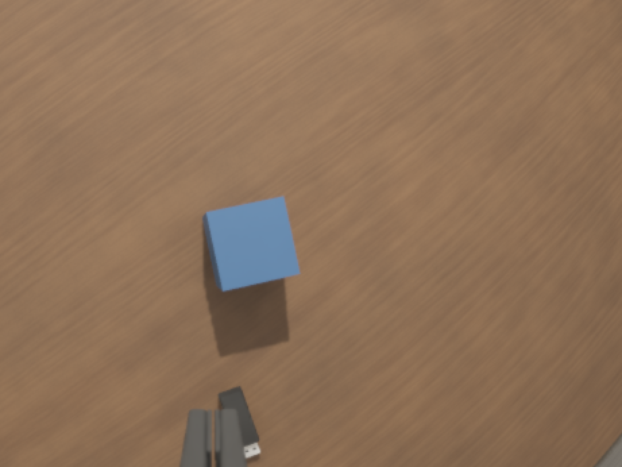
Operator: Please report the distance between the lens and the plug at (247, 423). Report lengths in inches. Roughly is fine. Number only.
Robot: 9
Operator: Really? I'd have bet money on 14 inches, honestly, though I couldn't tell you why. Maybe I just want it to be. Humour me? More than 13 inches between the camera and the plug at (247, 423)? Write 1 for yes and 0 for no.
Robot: 0
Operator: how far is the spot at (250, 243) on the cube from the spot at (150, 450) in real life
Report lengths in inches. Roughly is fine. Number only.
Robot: 4
